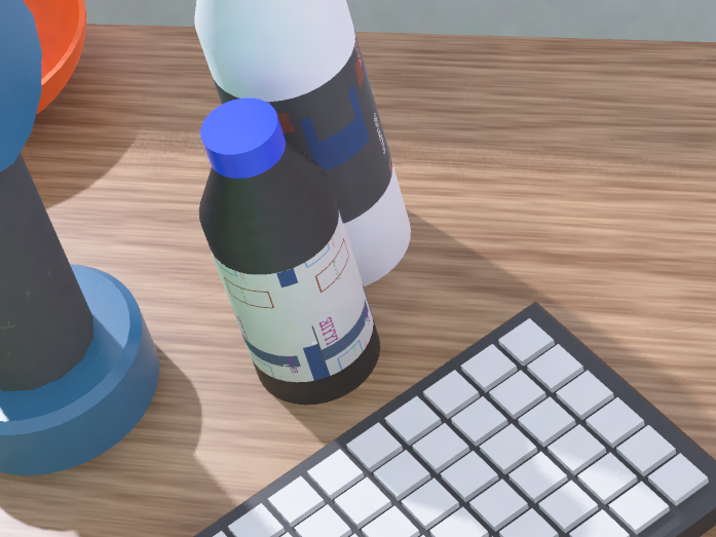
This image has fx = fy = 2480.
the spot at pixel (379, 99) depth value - 1129 mm
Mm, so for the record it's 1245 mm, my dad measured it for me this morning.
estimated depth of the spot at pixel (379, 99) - 1245 mm
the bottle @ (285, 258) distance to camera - 1049 mm
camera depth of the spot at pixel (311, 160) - 1063 mm
